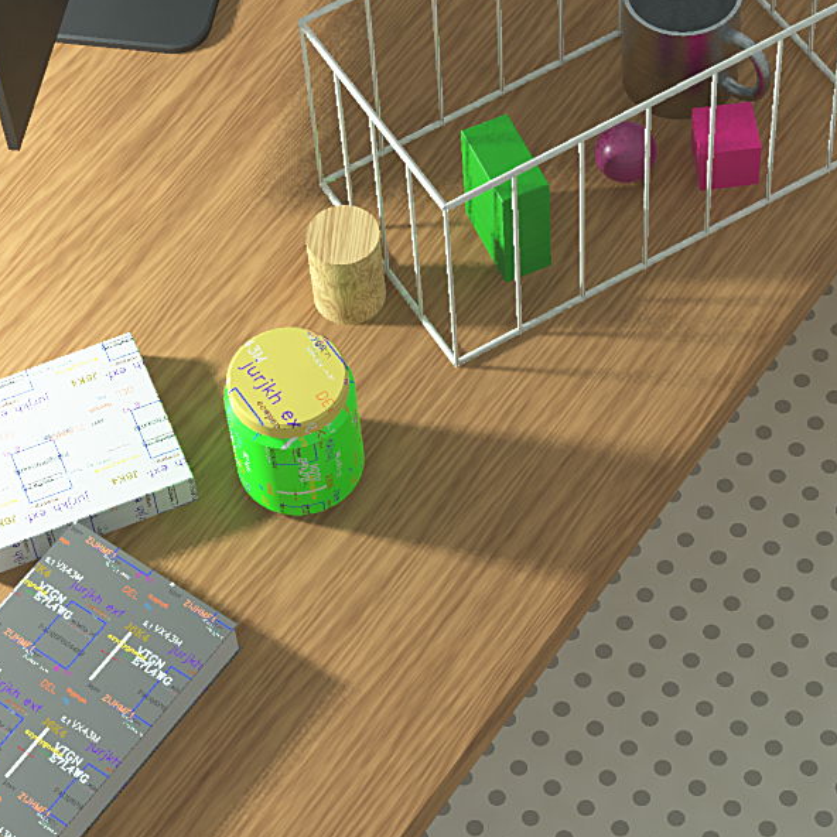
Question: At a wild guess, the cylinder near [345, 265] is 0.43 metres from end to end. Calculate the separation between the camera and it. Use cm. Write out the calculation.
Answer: Real span ~ 8.3 cm
Edges: (338, 205), (355, 323)
Span in pixels = sqrt((355 - 338)**2 + (323 - 205)**2) = 119 px
Focal length ~ 2790 px
Distance = focal length * real span / span in pixels = 2790 * 8.3 / 119 = 194.6 cm
